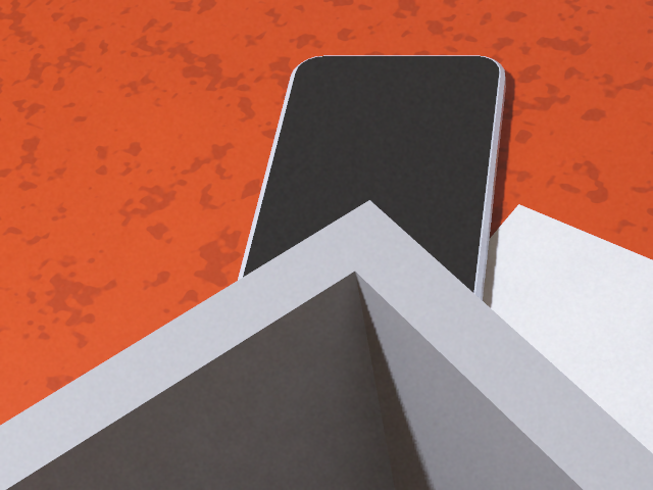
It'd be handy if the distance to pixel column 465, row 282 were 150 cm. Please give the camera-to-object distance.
43 cm
